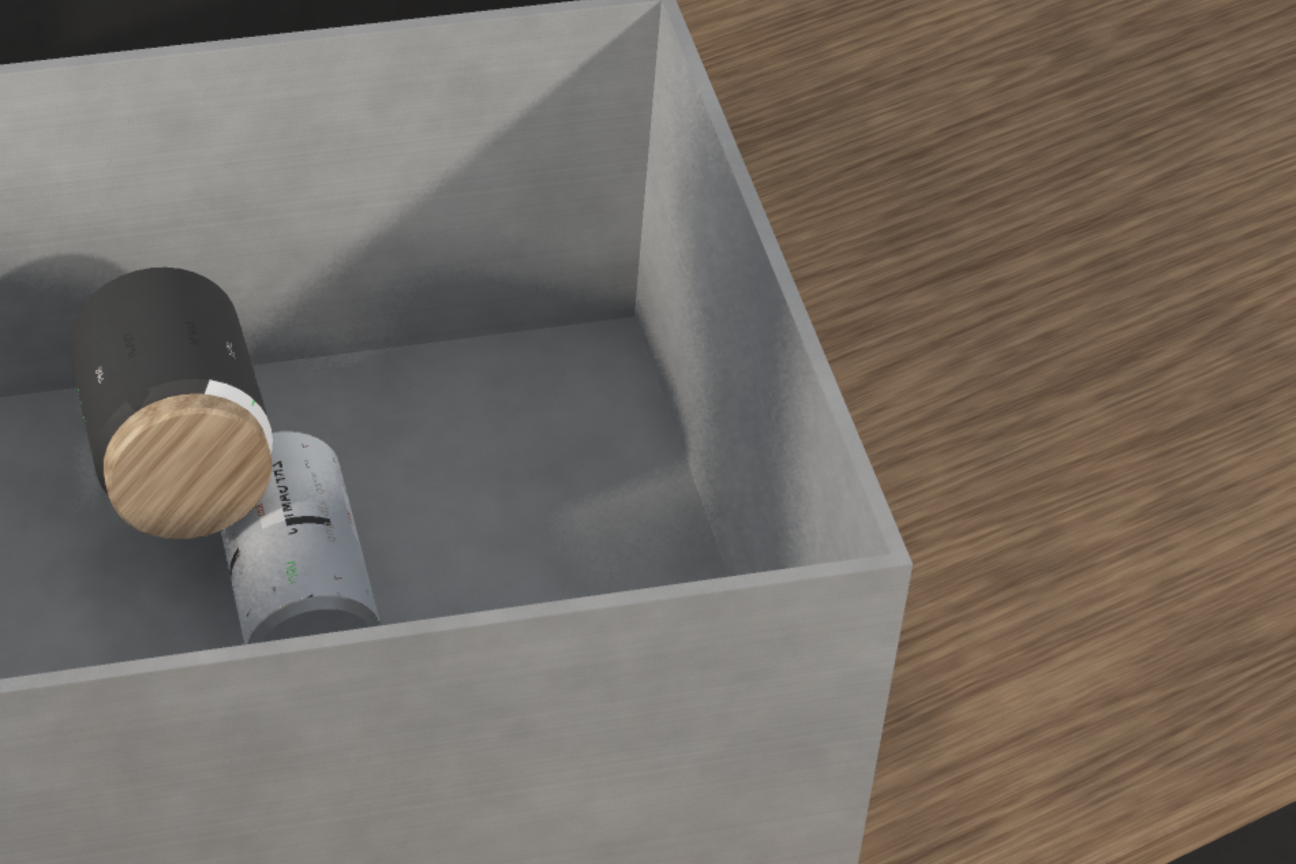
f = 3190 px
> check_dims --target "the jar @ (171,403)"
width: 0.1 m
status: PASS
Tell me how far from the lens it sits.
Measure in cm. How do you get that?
True size = 10.0 cm (given)
Edge pixels: (84, 422), (257, 383)
Size in the image = sqrt((257 - 84)^2 + (422 - 383)^2) = 177 px
Depth = focal length * true size / size in the image = 3190 * 10.0 / 177 = 180.2 cm
